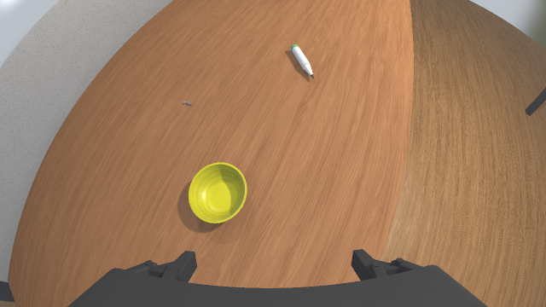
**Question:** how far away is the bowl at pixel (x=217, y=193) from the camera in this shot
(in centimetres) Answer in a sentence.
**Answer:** Its depth is about 33.2 cm.

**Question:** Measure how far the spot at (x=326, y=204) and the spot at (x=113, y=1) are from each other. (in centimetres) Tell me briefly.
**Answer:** Close to 93.8 cm.

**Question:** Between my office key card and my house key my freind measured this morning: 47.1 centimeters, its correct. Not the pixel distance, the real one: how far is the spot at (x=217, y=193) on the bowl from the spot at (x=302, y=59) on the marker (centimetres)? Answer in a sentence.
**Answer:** My estimate is 30.4 cm.

